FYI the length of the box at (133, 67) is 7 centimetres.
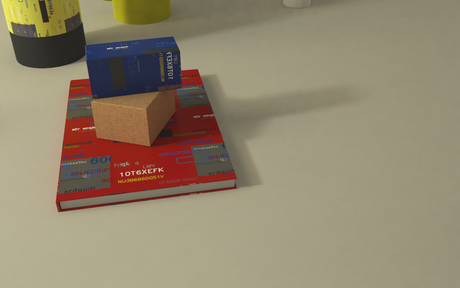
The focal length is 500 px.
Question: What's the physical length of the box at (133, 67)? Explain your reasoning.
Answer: Actual size ≈ 7.0 cm (from the question)
So the length is 7.0 cm.
